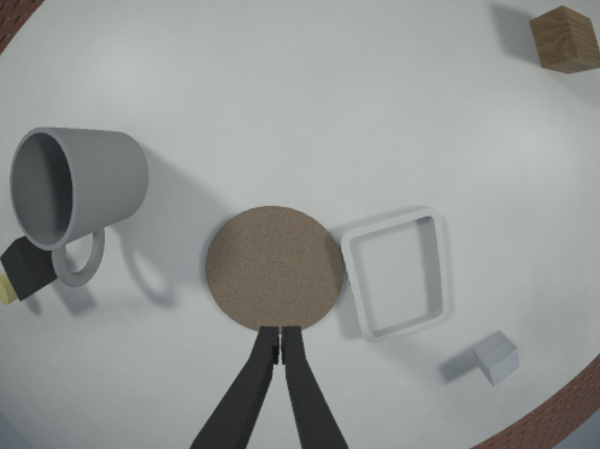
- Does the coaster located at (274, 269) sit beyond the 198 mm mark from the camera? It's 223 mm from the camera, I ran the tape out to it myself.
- Yes
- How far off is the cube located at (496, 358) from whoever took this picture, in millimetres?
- 218 mm
